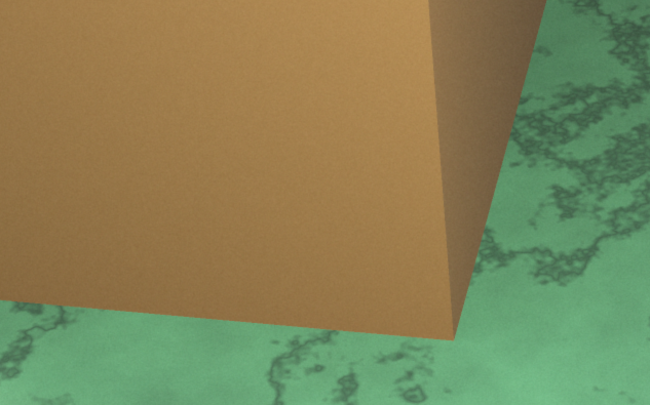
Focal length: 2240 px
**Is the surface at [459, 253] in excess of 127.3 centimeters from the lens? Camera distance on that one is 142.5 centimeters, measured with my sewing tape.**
yes

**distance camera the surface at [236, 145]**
approximately 136.5 centimeters

